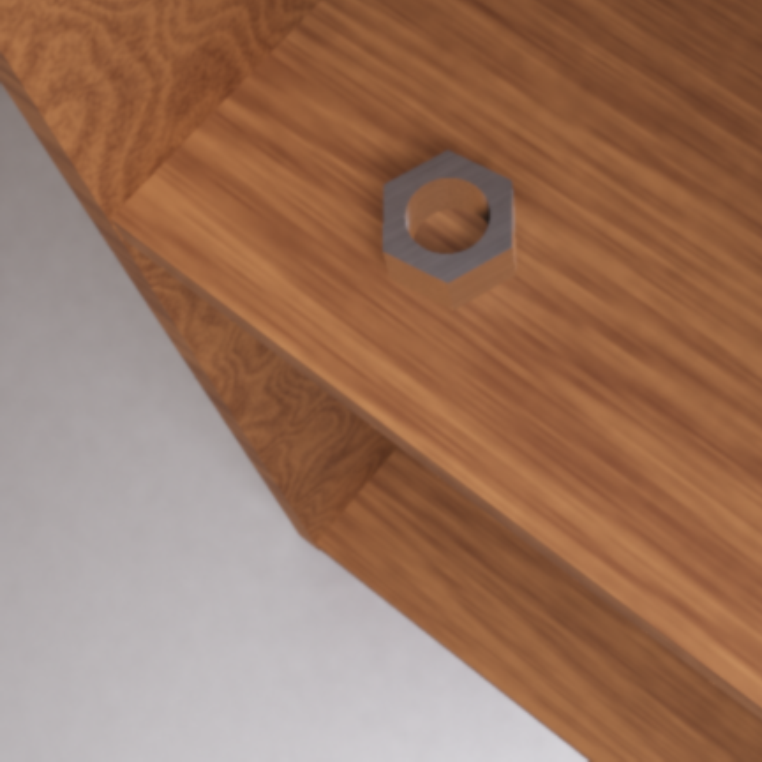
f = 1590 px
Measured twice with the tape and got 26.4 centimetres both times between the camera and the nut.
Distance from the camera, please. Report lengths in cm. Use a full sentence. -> The camera is separated from the nut by 26.4 centimeters.
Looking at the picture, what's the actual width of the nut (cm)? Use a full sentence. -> Width-wise, the nut comes in at 2.1 centimeters.
